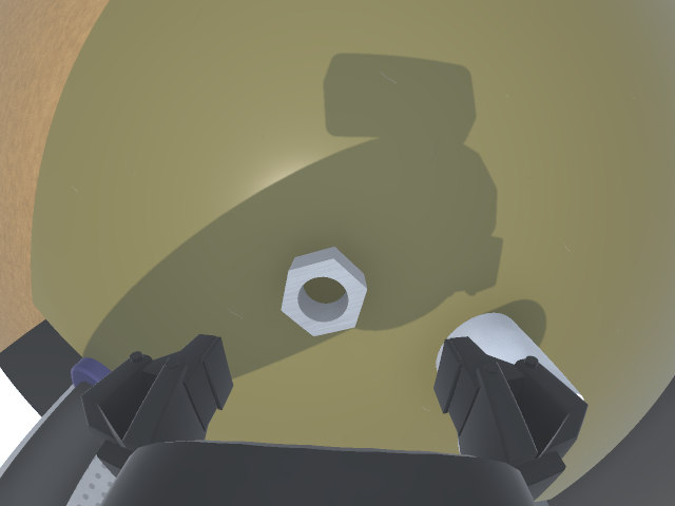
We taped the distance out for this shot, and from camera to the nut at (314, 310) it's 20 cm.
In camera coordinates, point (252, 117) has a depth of 17.2 cm.
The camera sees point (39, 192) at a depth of 18.3 cm.
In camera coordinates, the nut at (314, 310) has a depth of 20 cm.
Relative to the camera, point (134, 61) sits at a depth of 15.1 cm.
